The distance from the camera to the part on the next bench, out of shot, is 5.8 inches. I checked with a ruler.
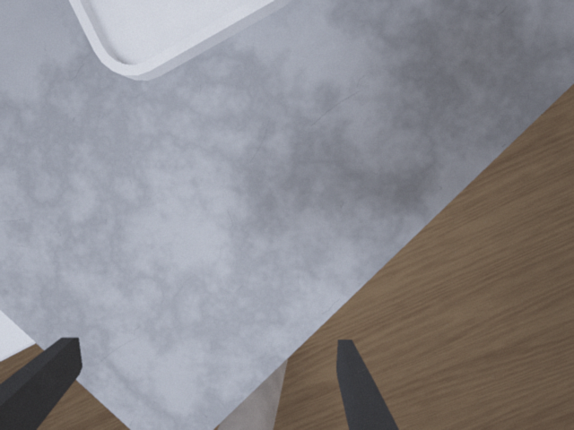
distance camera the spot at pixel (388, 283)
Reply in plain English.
38.9 inches from the camera.

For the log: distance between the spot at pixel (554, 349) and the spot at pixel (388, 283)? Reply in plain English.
Estimated: 19.2 inches.

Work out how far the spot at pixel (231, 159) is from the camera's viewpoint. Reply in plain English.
Looks like 8.5 inches.

